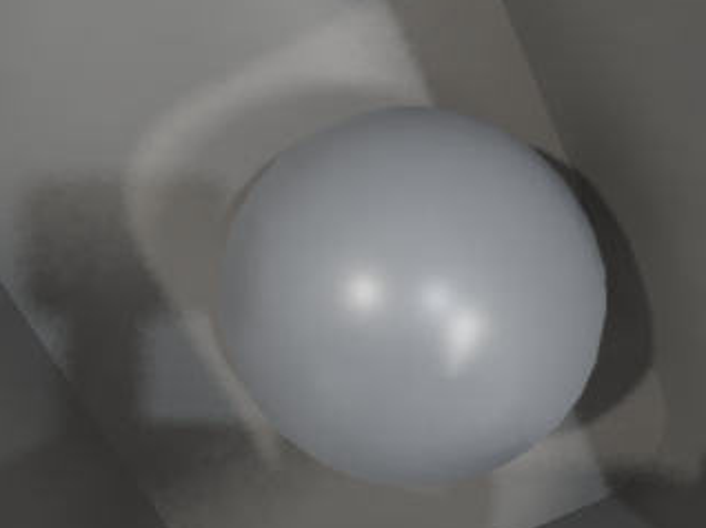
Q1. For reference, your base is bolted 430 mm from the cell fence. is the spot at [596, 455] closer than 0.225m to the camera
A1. yes

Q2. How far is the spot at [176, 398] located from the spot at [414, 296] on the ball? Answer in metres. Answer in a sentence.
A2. A straight line from the spot at [414, 296] on the ball to the spot at [176, 398] would be 0.079m long.

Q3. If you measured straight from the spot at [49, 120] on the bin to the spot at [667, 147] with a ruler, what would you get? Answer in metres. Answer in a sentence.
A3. The vector from the spot at [49, 120] on the bin to the spot at [667, 147] has a length of 0.098m.

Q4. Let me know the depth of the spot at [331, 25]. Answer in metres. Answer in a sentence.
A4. The spot at [331, 25] is at a depth of 0.14m.

